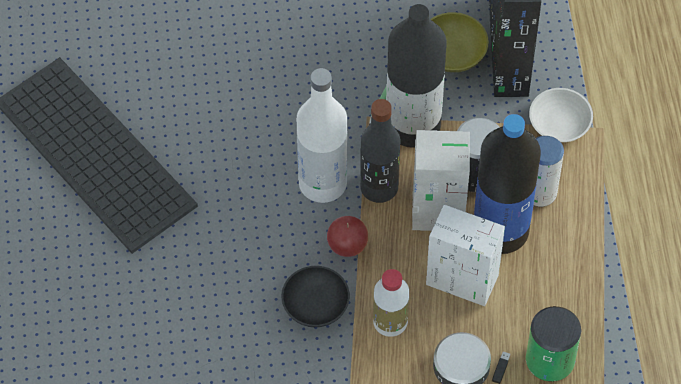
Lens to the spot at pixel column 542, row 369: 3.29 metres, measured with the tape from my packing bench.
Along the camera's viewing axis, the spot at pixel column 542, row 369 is 3.29 metres out.
